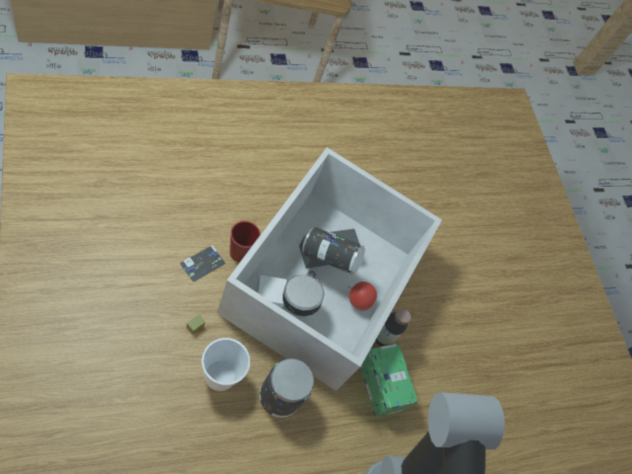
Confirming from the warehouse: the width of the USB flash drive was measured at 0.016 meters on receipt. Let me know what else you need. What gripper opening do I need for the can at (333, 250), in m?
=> 0.06 meters.
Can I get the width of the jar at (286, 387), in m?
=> 0.09 meters.
